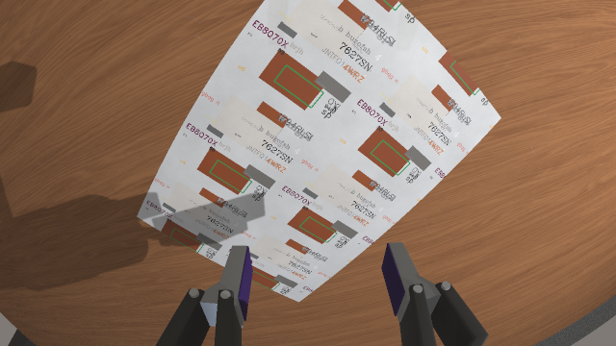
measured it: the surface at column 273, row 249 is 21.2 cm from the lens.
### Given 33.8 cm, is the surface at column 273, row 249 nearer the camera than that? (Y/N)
Y

